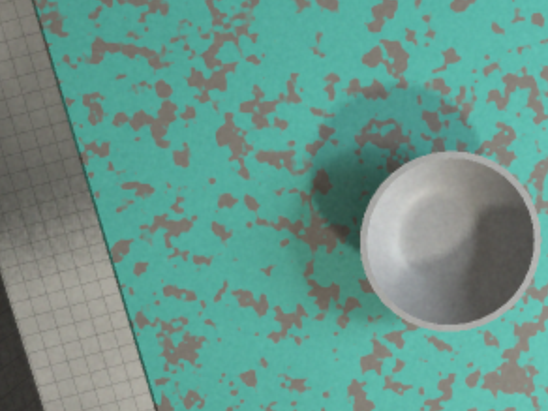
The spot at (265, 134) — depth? 383 mm
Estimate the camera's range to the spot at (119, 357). 1150 mm
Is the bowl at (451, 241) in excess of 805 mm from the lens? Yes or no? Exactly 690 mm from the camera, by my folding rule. no
